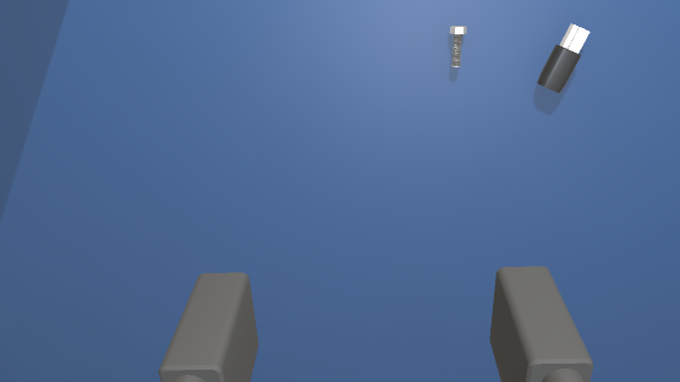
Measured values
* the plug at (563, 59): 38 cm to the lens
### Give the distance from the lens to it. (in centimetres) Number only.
38

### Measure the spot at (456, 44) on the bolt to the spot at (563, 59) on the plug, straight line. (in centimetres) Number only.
6.9

